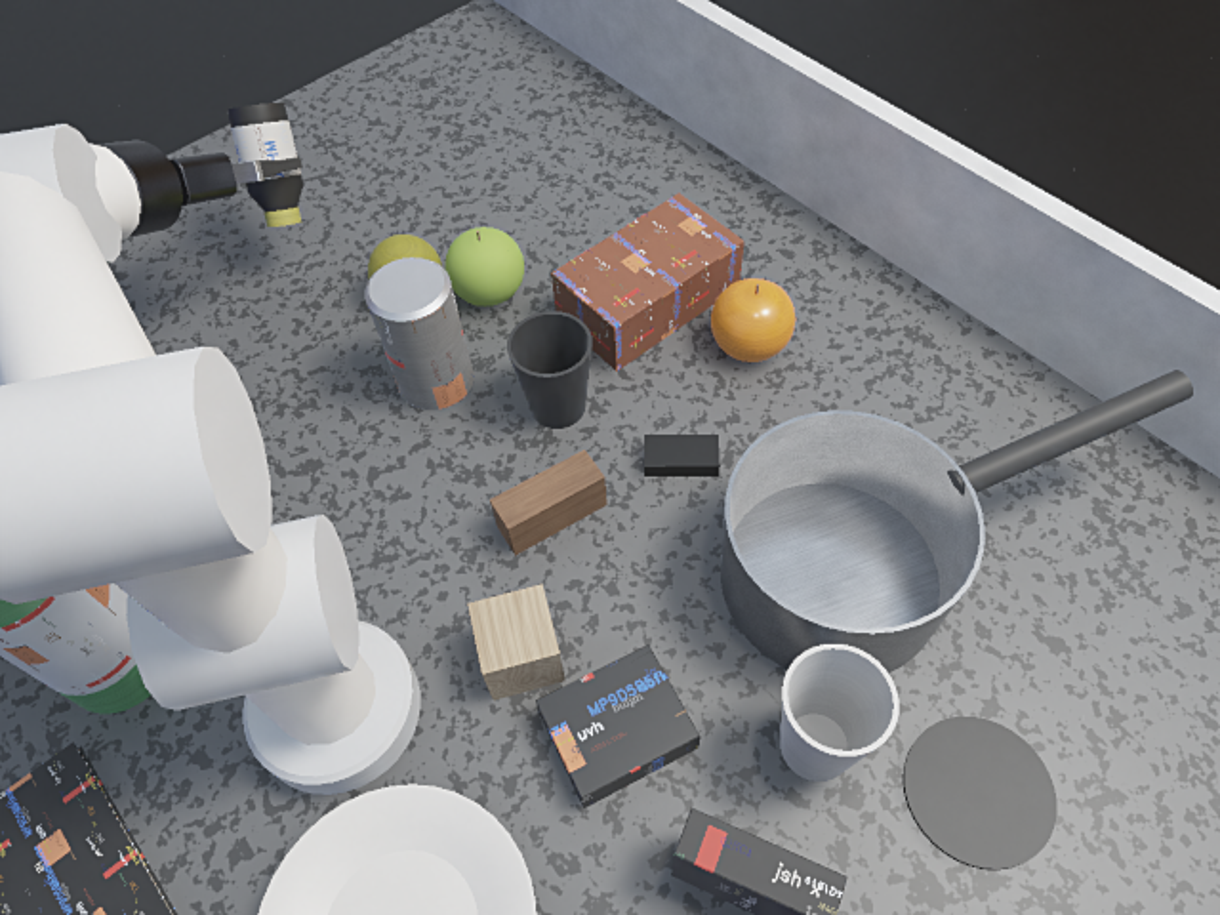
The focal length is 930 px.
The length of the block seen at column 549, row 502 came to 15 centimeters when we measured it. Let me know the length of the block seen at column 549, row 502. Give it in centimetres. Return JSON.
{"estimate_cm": 15}
